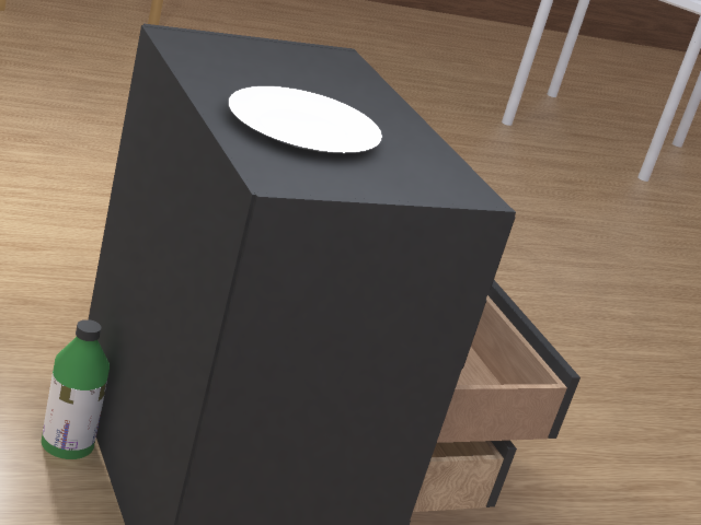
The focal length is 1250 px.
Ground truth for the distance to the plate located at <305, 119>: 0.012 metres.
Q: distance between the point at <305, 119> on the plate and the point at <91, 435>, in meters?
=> 0.53 metres
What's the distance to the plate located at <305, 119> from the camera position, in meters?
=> Roughly 1.38 metres. The 0.012 metres figure must have the wrong number or unit.
